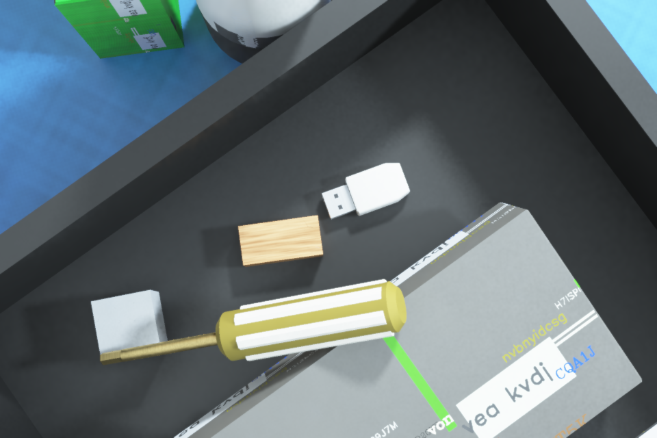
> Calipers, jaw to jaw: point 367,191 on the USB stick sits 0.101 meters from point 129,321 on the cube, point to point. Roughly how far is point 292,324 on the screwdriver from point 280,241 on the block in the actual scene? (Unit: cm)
5.4 centimeters
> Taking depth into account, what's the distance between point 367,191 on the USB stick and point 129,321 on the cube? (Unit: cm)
10.1 centimeters
